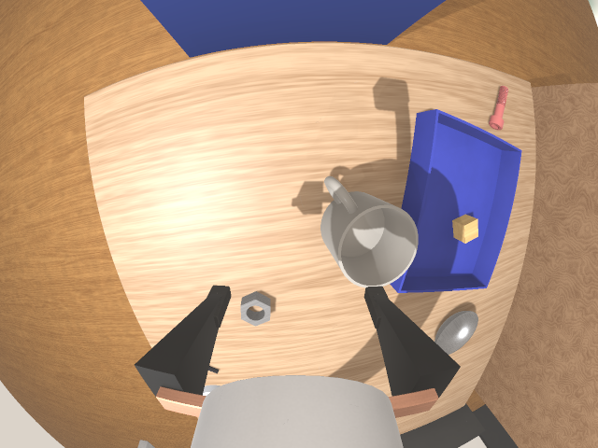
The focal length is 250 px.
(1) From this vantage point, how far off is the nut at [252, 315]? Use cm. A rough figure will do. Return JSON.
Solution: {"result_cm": 32}
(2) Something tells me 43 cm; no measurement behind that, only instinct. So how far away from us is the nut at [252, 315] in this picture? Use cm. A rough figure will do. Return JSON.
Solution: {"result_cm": 32}
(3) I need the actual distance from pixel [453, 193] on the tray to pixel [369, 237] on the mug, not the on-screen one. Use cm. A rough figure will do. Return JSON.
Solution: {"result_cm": 15}
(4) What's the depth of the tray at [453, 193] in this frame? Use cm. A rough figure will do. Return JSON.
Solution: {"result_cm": 31}
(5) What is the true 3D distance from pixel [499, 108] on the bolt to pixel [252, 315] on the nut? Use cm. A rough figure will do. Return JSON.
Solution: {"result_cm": 48}
